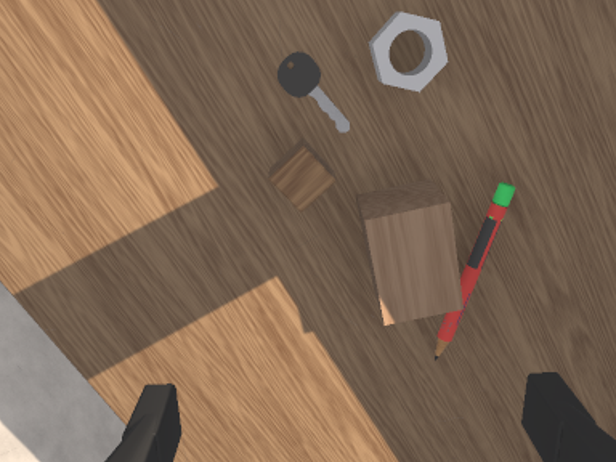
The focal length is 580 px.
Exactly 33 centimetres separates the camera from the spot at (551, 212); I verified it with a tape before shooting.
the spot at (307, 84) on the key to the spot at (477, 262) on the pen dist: 13.6 centimetres
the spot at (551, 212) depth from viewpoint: 33 centimetres
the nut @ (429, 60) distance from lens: 28.8 centimetres
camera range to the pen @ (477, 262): 32.9 centimetres
